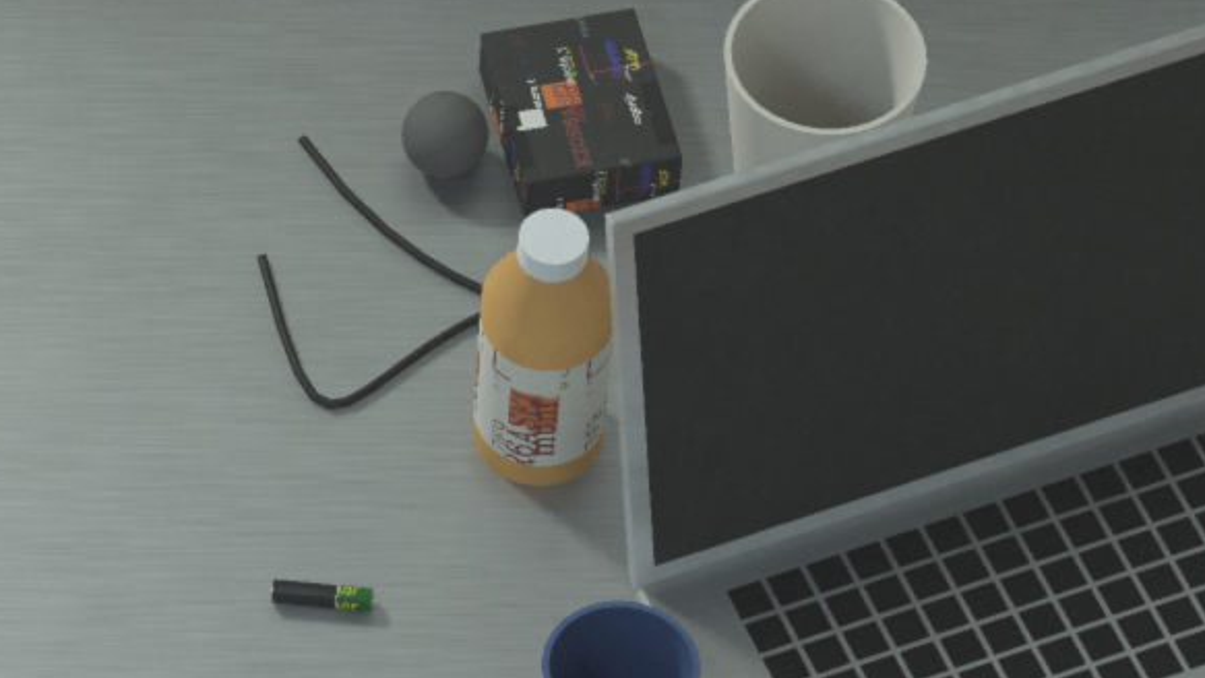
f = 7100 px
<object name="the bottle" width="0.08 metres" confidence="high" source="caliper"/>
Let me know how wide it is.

0.08 metres

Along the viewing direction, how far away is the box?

4.51 metres

